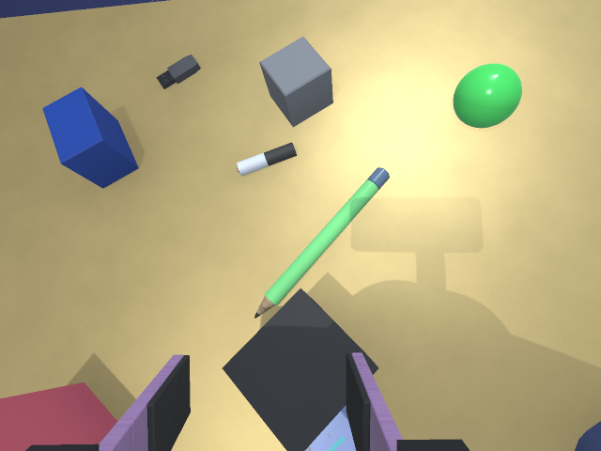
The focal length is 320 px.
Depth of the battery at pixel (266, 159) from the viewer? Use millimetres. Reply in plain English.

It's about 235 mm away.

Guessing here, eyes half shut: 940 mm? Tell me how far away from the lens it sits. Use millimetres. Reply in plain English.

Looks like 235 mm.

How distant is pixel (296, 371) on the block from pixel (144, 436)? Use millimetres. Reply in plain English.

Approximately 66 mm.

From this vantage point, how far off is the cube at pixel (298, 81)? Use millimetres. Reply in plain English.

Its depth is about 219 mm.

